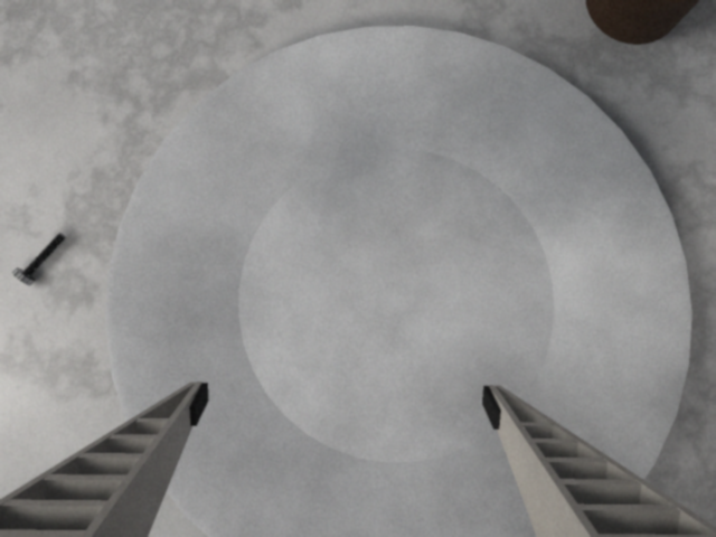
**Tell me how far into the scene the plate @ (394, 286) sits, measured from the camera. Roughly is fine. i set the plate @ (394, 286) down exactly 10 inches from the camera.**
The camera is 10 inches from the plate @ (394, 286).

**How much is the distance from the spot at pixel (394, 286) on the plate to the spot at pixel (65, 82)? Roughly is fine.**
Straight line: 7 inches.

